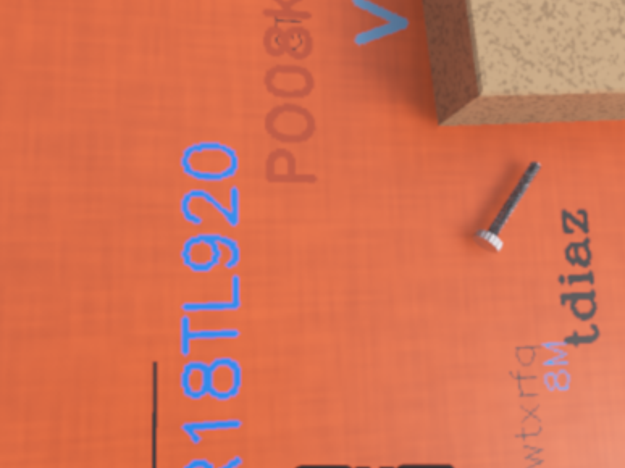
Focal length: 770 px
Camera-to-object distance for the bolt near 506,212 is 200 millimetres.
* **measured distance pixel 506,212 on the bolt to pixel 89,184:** 105 millimetres
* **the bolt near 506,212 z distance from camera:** 200 millimetres
